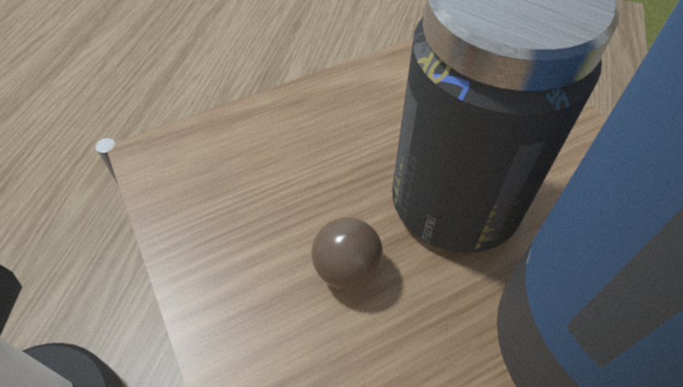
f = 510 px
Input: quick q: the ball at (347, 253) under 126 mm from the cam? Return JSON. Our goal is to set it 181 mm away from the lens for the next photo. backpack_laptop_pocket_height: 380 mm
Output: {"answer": false}
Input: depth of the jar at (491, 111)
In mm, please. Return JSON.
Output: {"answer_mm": 152}
